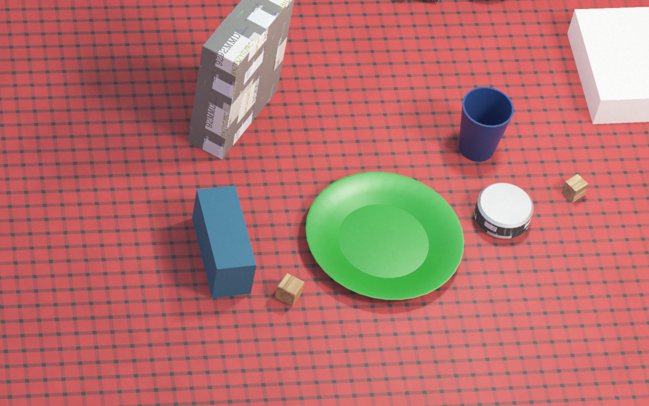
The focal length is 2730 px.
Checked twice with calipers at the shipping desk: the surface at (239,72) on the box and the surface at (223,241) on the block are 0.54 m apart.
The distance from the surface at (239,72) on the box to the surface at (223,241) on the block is 0.54 m.
